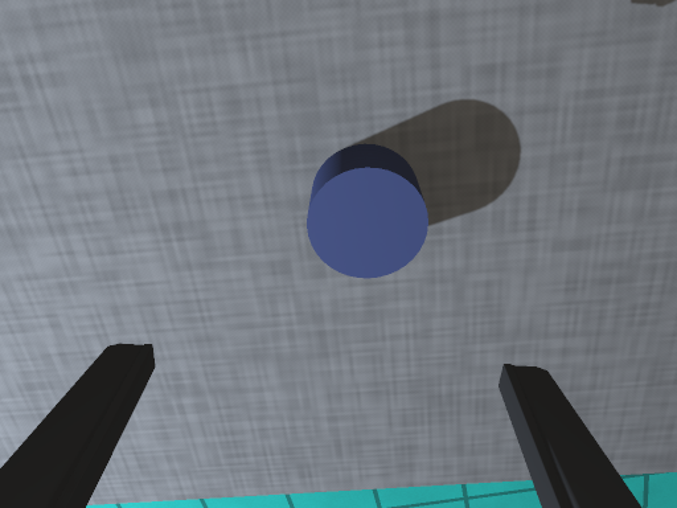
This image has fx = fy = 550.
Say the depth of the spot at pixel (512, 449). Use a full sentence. The range from the camera to the spot at pixel (512, 449) is 24.7 centimetres.
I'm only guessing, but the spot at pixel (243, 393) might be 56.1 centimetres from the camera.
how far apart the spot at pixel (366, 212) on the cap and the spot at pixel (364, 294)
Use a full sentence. As the crow flies, the spot at pixel (366, 212) on the cap to the spot at pixel (364, 294) is 5.1 centimetres.
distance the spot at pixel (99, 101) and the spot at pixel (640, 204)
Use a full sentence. Taking depth into account, the spot at pixel (99, 101) and the spot at pixel (640, 204) are 18.7 centimetres apart.
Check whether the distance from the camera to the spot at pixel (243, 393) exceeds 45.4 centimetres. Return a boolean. false
